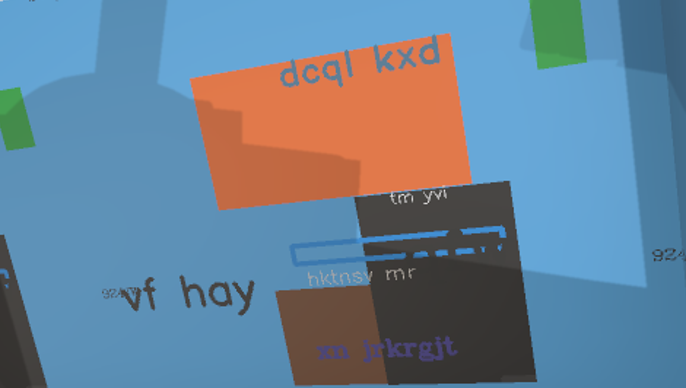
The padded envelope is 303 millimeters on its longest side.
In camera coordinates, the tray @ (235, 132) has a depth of 232 millimeters.
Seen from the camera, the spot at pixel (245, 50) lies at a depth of 223 millimeters.
